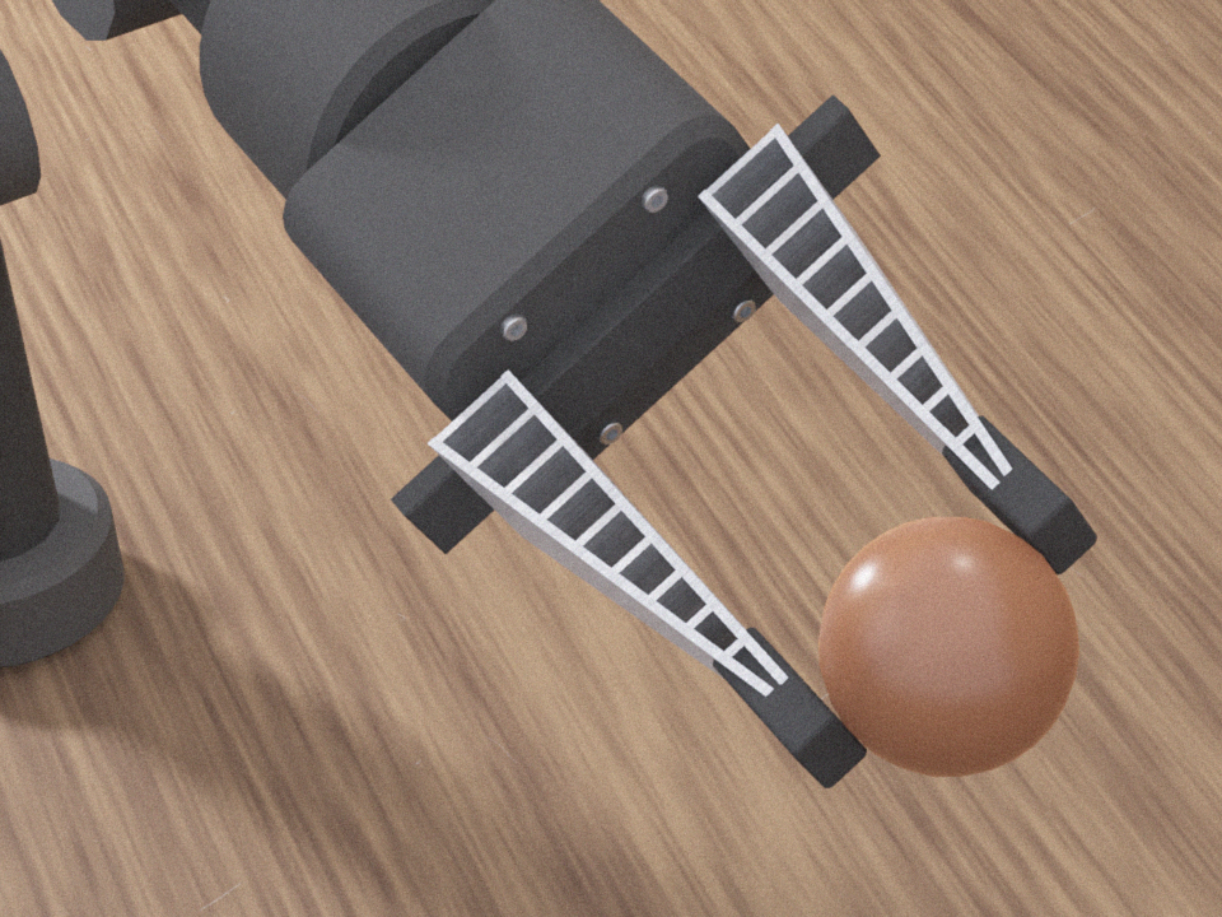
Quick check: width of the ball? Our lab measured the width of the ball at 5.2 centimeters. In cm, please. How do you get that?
True size = 5.2 cm (given)
There's nothing to calculate: the width is 5.2 cm.
